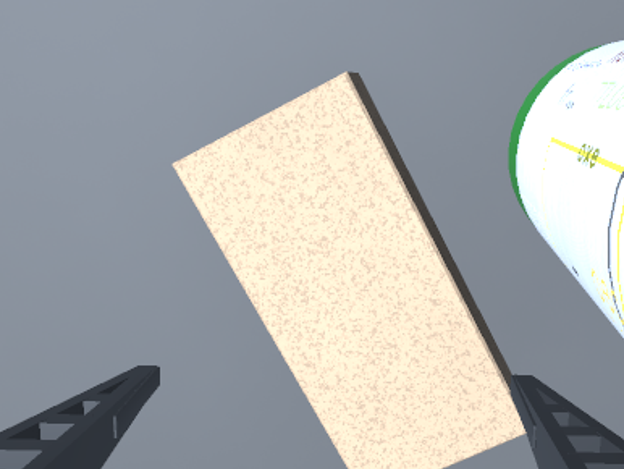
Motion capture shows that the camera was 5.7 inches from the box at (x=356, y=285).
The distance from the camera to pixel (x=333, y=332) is 5.9 inches.
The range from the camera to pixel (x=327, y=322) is 5.8 inches.
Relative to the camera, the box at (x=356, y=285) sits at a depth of 5.7 inches.
